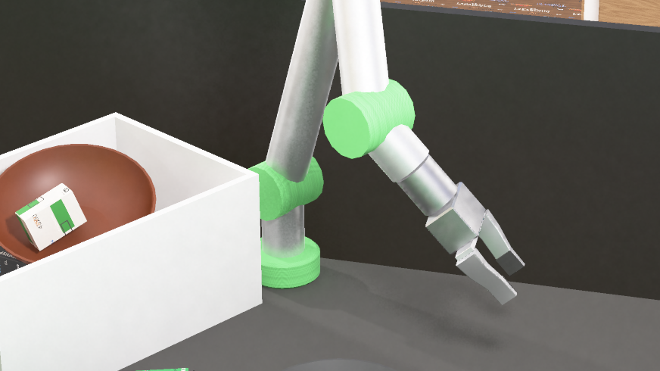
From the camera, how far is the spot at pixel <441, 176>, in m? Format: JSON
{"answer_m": 2.29}
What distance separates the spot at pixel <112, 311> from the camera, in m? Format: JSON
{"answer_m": 2.36}
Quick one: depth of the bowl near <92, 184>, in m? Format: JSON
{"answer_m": 2.49}
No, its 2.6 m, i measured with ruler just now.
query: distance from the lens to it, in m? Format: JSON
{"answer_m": 2.6}
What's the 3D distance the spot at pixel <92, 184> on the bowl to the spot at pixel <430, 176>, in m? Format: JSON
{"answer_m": 0.46}
